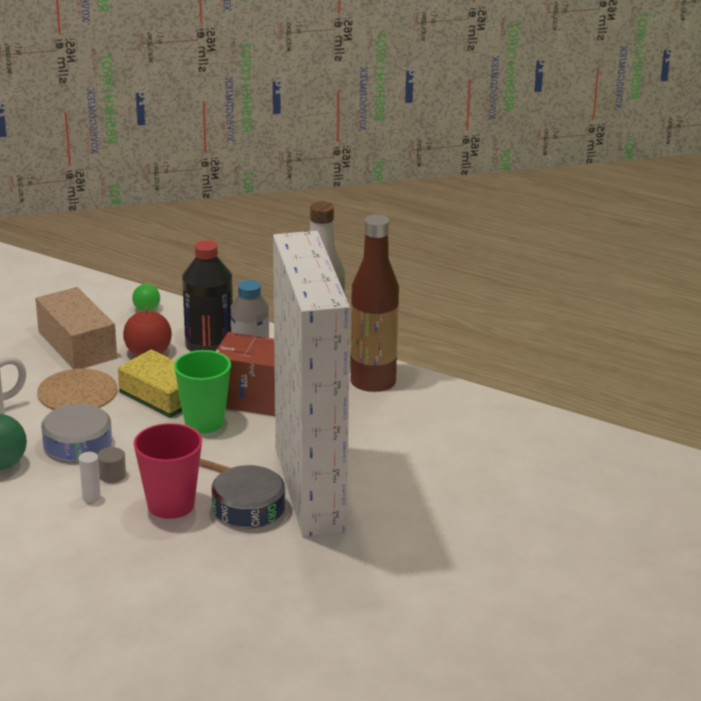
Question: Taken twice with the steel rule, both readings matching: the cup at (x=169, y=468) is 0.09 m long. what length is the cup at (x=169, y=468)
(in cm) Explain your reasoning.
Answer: Physical size = 9.0 cm (your figure)
Answer: 9.0 cm
